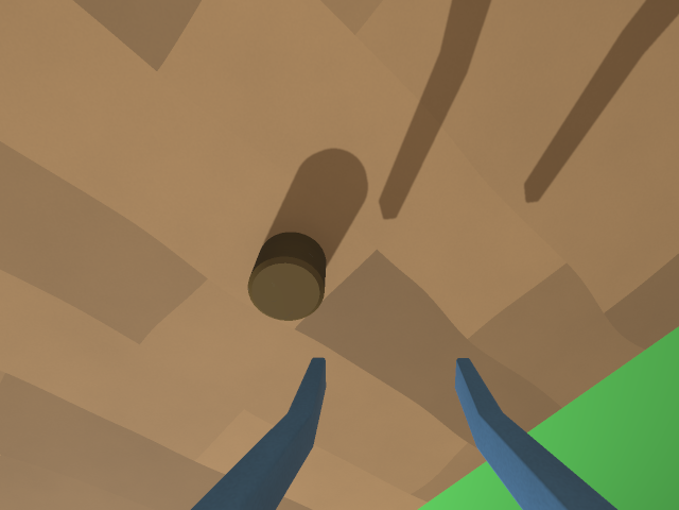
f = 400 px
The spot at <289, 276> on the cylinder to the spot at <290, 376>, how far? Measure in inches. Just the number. 2.6
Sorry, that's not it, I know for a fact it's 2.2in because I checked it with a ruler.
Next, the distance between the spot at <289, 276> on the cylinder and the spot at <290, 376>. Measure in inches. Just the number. 2.2
